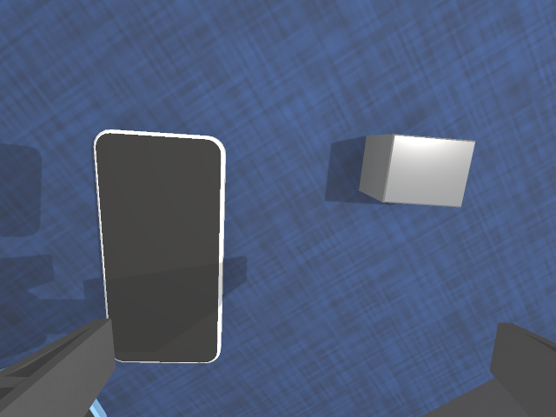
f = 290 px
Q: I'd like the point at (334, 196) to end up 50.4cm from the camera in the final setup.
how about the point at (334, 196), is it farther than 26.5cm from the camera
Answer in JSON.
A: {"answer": false}
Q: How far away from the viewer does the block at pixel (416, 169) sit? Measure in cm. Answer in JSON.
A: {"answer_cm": 14.7}
